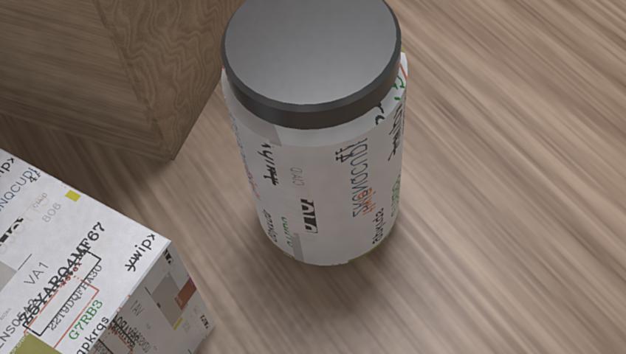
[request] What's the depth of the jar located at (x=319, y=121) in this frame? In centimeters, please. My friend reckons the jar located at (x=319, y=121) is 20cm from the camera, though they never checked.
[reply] 26cm
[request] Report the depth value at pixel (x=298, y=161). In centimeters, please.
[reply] 28cm
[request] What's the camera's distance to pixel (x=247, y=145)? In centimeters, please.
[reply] 29cm
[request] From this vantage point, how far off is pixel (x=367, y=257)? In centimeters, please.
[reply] 37cm
